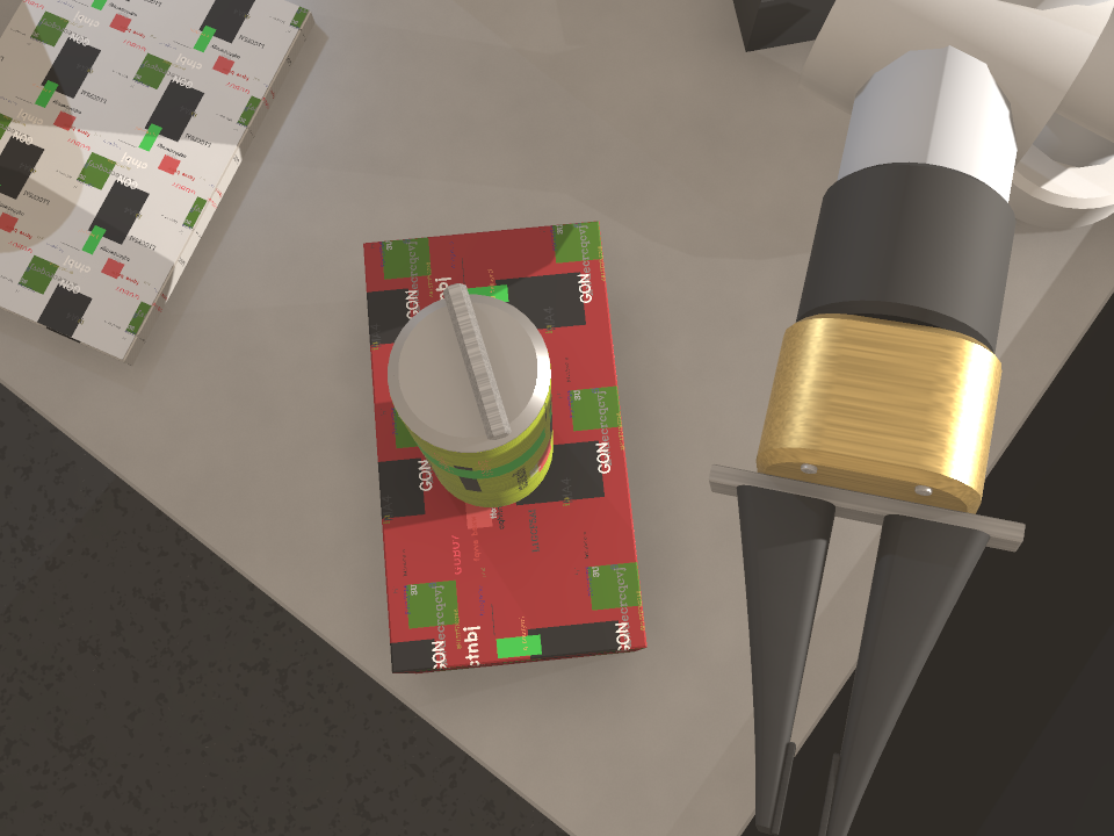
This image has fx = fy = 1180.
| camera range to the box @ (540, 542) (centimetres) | 50 |
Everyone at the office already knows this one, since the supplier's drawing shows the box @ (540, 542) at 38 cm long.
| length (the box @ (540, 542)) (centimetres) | 38 |
